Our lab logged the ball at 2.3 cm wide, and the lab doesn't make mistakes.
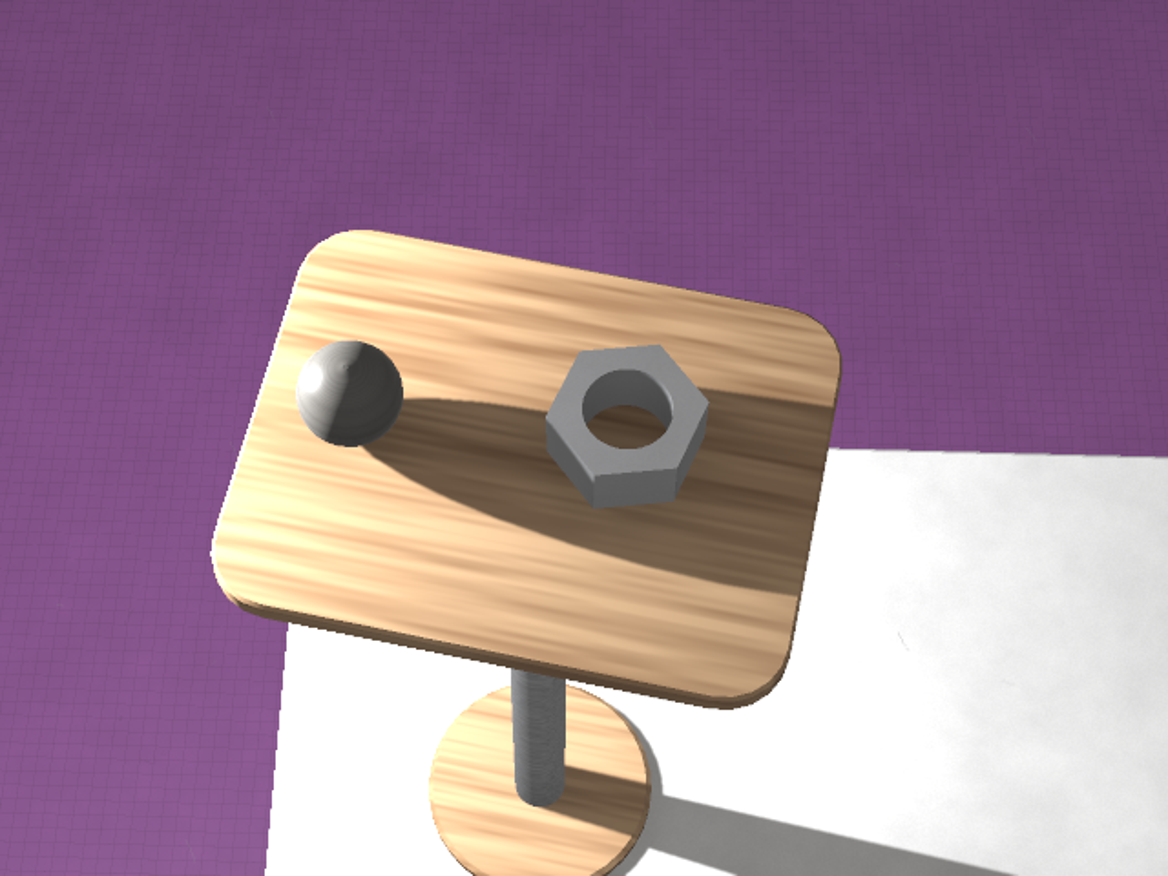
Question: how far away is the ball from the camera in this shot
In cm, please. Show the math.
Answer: Actual span = 2.3 cm (your figure)
Edge pixels: (296, 393), (402, 393)
Span in pixels = 402 - 296 = 106 px
Focal length ~ 2240 px
Distance = focal length * actual span / span in pixels = 2240 * 2.3 / 106 = 48.6 cm
